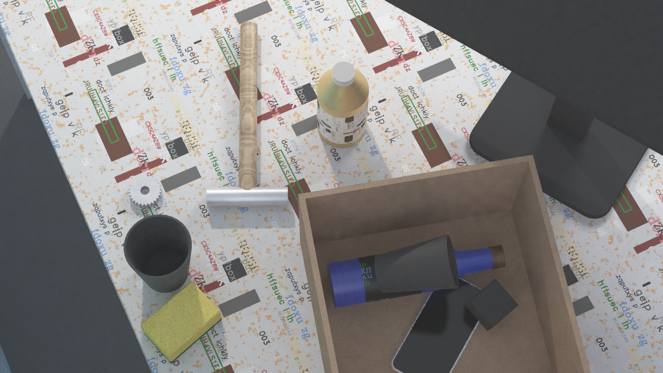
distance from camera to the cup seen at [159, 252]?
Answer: 1.8 m
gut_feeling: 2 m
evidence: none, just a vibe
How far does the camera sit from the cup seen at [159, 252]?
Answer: 1.8 m
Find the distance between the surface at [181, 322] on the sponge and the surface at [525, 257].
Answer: 0.5 m
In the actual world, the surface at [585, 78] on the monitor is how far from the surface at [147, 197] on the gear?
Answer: 0.6 m
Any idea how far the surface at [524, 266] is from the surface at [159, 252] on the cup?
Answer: 0.5 m
